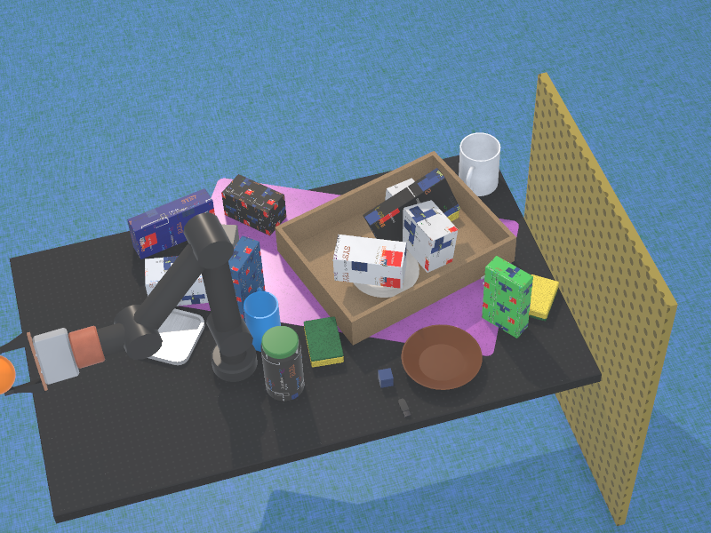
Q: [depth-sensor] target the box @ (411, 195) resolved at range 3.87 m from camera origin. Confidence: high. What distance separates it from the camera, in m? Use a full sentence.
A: Along the camera's viewing axis, the box @ (411, 195) is 3.87 m out.
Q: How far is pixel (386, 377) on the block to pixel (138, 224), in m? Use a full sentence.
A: The direct distance between pixel (386, 377) on the block and pixel (138, 224) works out to 0.85 m.
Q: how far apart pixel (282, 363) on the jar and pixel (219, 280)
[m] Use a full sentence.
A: The direct distance between pixel (282, 363) on the jar and pixel (219, 280) works out to 0.29 m.
